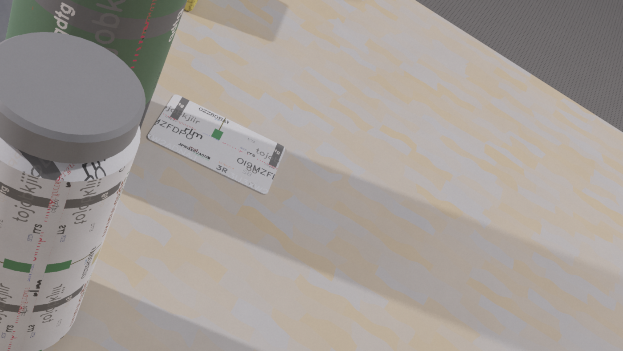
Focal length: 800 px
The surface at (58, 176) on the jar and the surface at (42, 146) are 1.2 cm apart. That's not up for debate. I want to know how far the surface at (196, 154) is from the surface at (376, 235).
11.2 cm
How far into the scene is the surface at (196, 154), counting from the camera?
44.6 cm
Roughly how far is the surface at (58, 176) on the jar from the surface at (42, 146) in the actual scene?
1.2 cm
